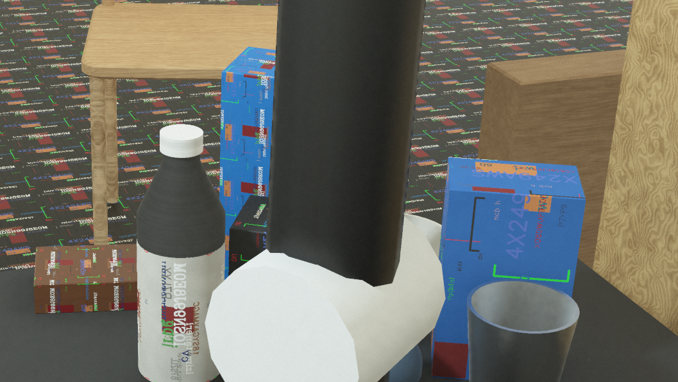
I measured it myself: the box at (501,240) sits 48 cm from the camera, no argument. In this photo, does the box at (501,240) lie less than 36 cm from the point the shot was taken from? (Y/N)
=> N
